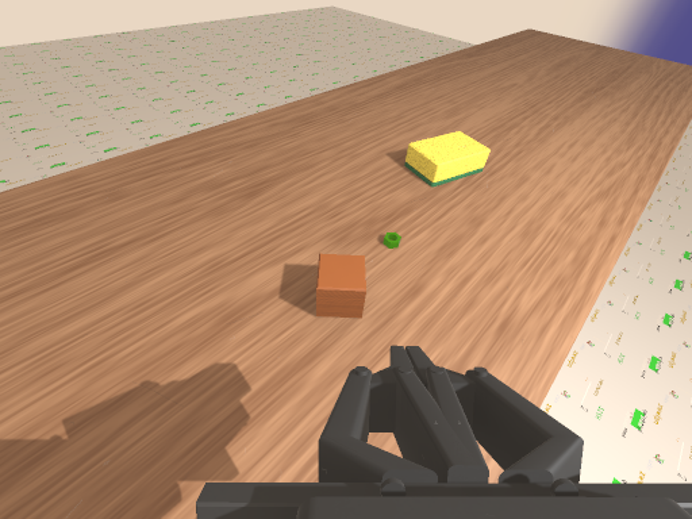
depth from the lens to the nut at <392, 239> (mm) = 361
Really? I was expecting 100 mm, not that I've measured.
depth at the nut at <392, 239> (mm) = 361
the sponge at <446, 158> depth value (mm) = 424
